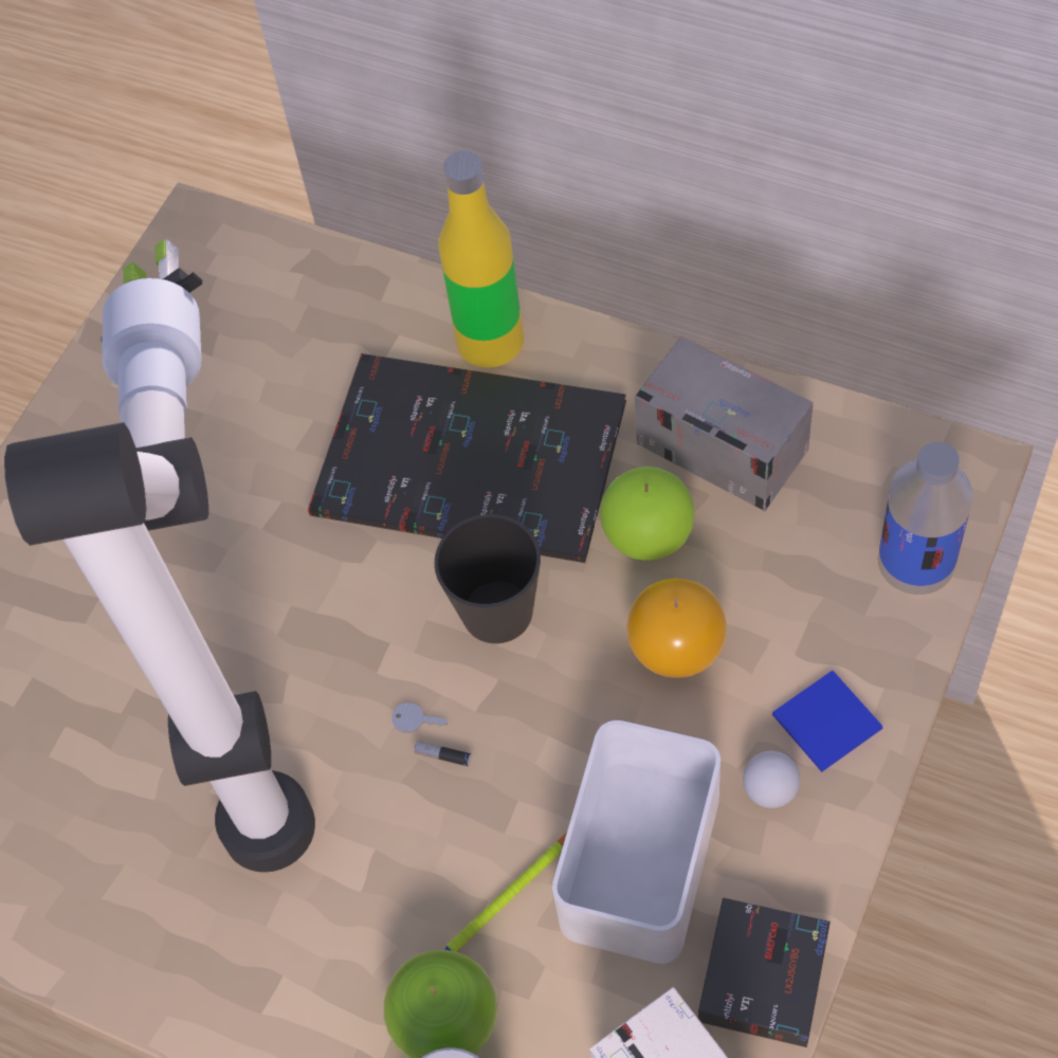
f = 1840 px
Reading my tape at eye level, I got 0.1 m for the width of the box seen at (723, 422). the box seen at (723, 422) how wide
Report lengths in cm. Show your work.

Actual size = 10.0 cm, as given
There's nothing to calculate: the width is 10.0 cm.
